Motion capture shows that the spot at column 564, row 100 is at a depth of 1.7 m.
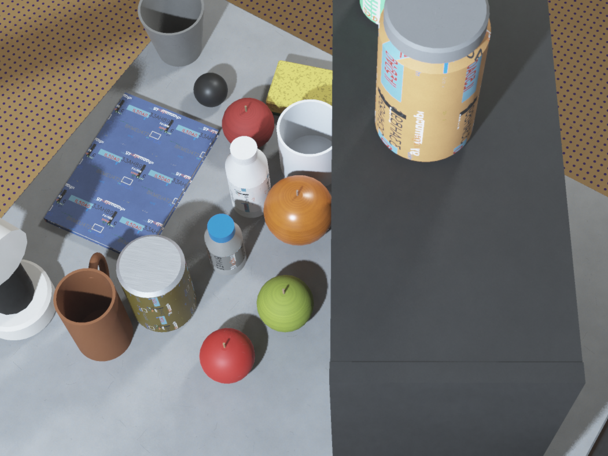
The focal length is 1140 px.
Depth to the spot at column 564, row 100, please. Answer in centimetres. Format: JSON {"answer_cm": 170}
